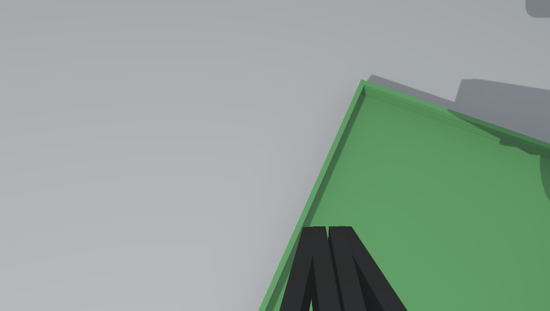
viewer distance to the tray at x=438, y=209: 8.9 inches.
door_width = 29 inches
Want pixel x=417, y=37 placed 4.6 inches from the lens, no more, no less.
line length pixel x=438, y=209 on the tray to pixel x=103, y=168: 7.6 inches.
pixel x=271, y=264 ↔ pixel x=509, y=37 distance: 8.1 inches.
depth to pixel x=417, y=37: 10.8 inches.
